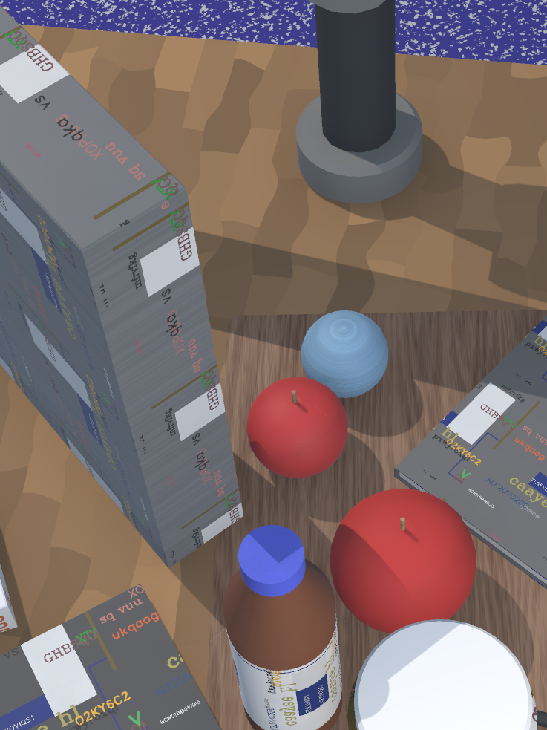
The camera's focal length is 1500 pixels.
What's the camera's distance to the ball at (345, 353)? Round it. Maybe 0.89 m.
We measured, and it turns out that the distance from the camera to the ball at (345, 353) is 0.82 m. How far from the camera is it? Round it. It's 0.82 m away.
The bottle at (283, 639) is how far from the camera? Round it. It's 0.65 m away.
